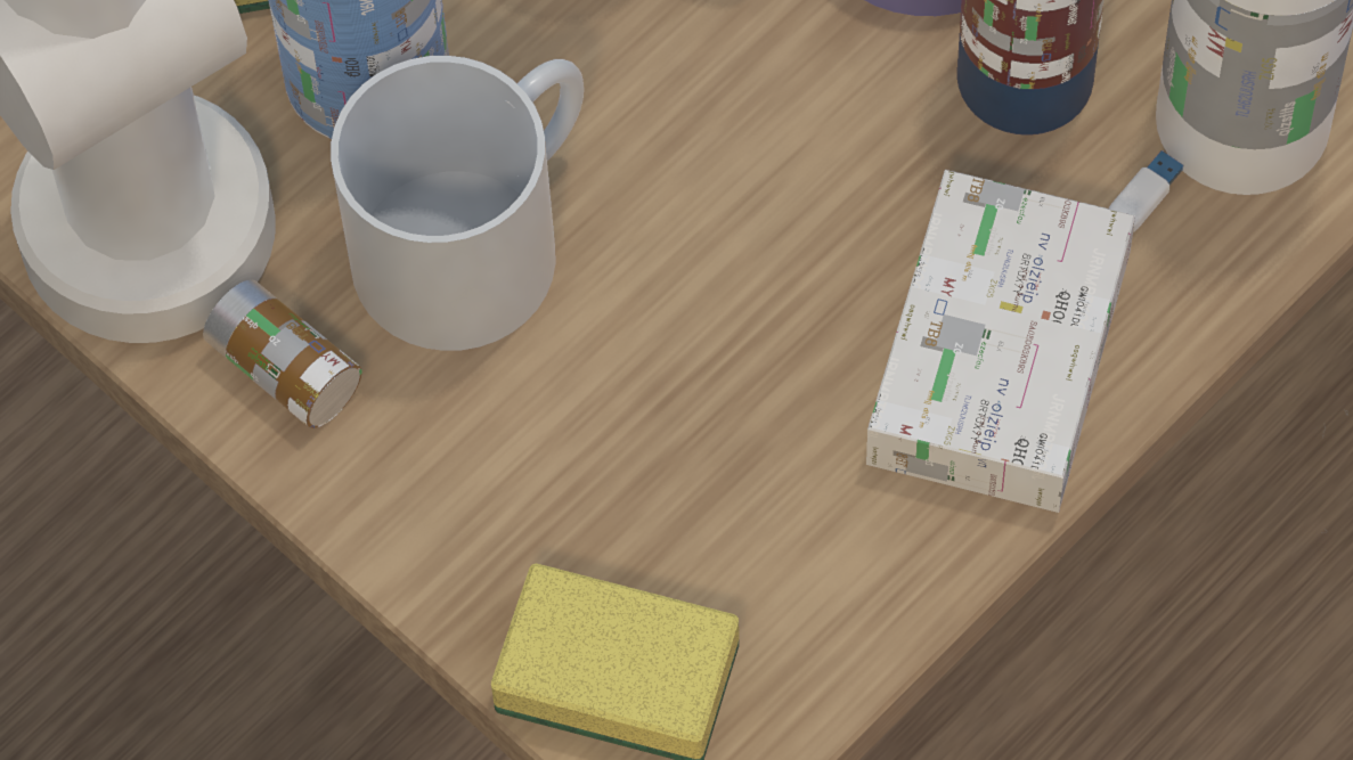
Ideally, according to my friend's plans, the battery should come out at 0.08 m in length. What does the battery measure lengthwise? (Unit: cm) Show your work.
Depth ≈ 190.3 cm
Endpoints: (218, 301), (344, 405)
Apparent size = √((344 - 218)² + (405 - 301)²) = 163 px
Focal length ≈ 4560 px
Physical size = depth × apparent size / focal length = 190.3 × 163 / 4560 = 6.8 cm
